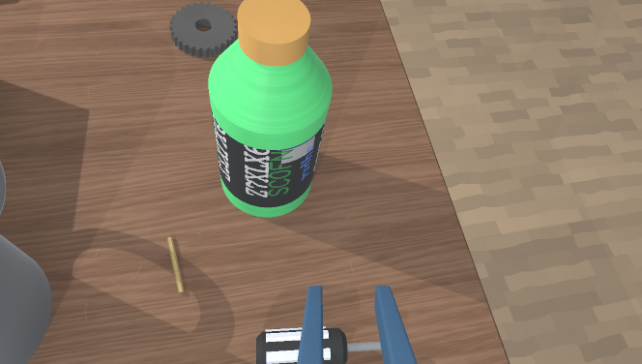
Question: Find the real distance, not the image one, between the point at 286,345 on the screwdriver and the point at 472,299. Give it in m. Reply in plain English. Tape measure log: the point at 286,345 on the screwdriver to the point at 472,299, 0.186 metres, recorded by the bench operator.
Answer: It's 0.186 metres, as stated.

